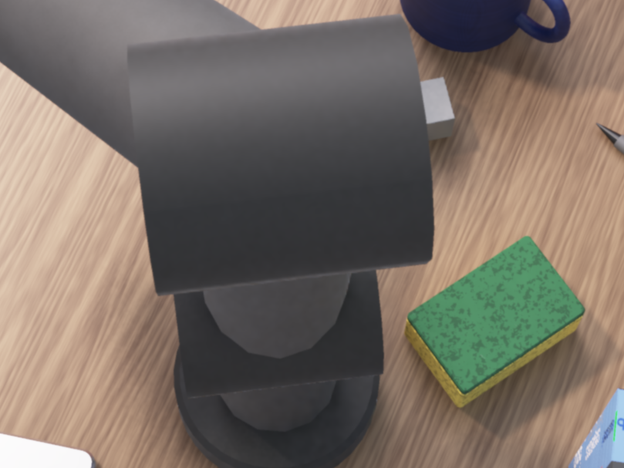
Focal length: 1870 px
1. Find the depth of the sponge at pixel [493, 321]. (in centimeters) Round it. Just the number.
115
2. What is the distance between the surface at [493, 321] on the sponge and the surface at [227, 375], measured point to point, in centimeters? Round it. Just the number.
24
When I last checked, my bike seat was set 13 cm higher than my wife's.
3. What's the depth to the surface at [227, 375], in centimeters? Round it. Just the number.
97
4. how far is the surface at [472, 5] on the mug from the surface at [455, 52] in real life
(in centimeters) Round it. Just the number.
7
